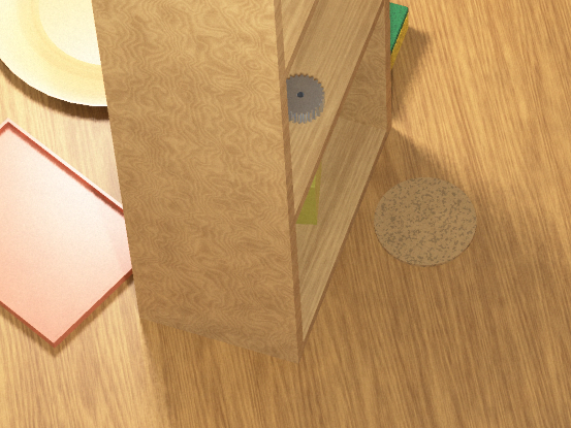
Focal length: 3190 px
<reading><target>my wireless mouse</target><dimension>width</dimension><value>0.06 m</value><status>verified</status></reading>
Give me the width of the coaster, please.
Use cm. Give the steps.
Depth ≈ 312.0 cm
Endpoints: (374, 222), (475, 222)
Size in the image = 475 − 374 = 101 px
Physical size = depth × size in the image / focal length = 312.0 × 101 / 3190 = 9.9 cm
